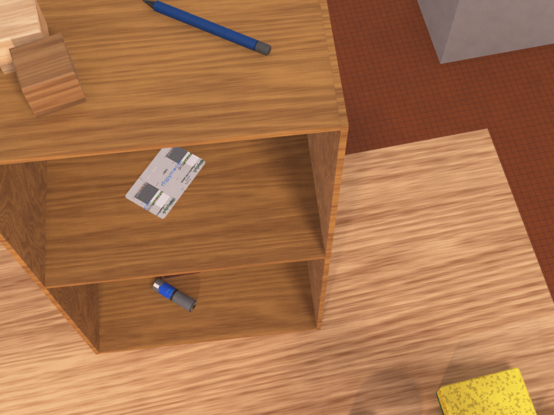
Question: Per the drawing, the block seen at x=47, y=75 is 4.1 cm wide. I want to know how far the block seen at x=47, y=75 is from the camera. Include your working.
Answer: True size ≈ 4.1 cm, as given
Edges: (20, 84), (74, 66)
Size in pixels = √((74 - 20)² + (84 - 66)²) = 57 px
Focal length ≈ 780 px
Distance = focal length × true size / size in pixels = 780 × 4.1 / 57 = 56.1 cm
